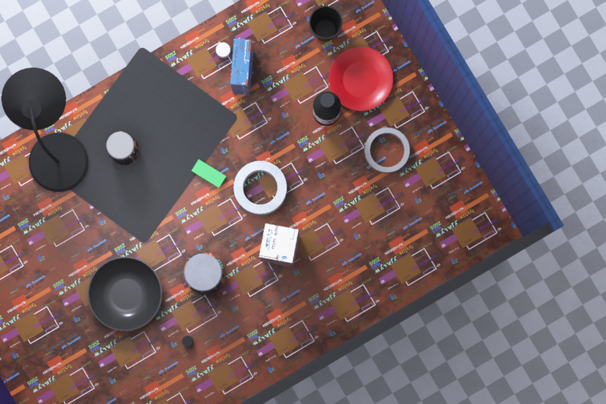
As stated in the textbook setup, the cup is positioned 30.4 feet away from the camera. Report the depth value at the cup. 30.4 feet
